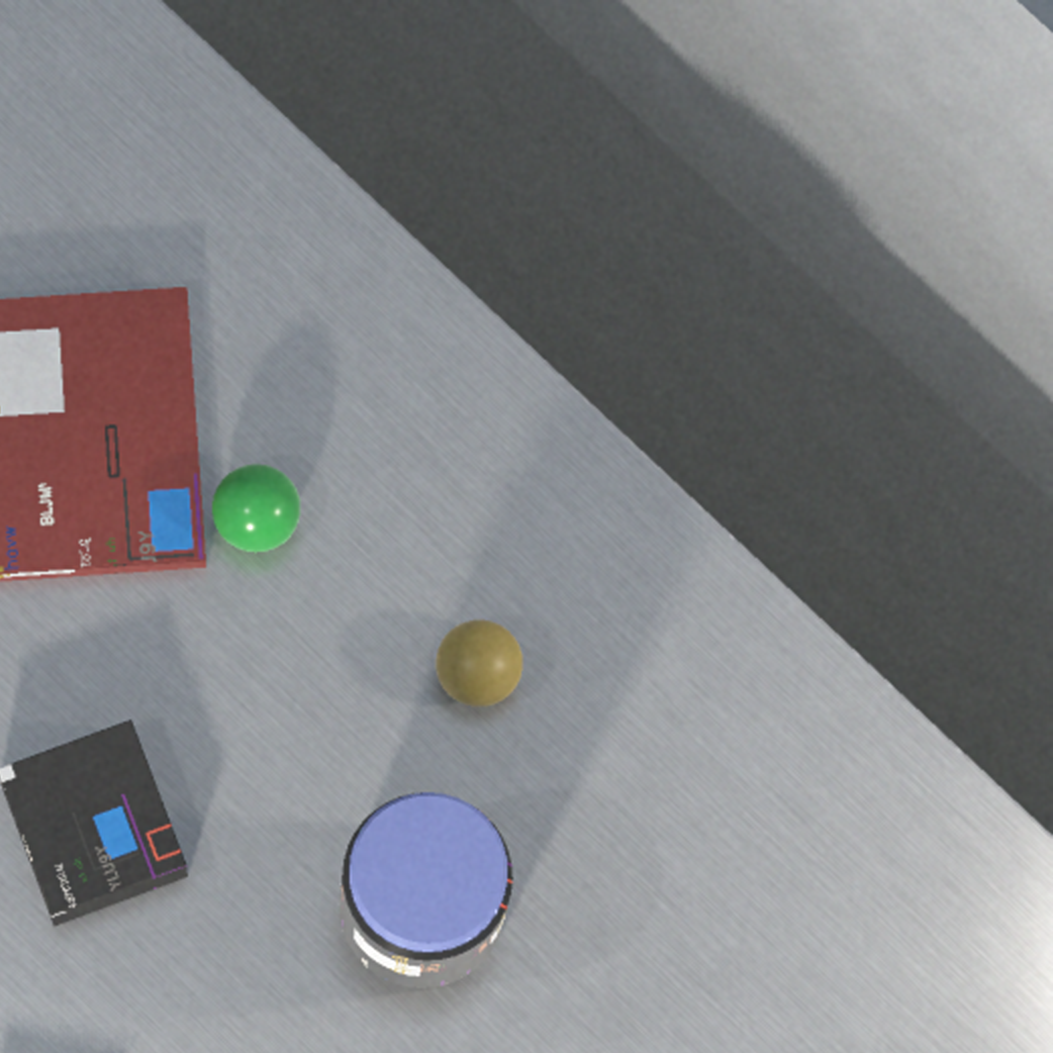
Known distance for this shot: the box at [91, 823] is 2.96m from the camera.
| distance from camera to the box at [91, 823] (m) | 2.96 |
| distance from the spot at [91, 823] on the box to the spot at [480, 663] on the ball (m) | 0.2 |
